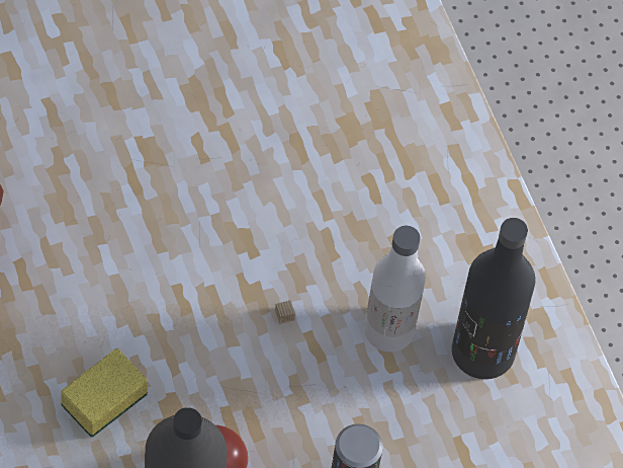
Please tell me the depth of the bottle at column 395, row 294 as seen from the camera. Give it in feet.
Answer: 11.3
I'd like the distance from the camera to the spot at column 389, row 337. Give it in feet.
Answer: 11.6
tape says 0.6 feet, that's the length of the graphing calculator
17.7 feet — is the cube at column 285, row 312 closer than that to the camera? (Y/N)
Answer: Y
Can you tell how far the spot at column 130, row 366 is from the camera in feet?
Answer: 11.4
